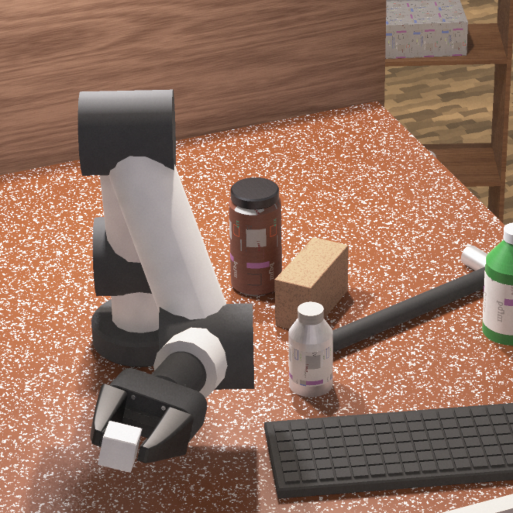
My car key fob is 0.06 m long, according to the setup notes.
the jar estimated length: 0.15 m.
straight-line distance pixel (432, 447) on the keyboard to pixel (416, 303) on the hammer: 0.29 m.
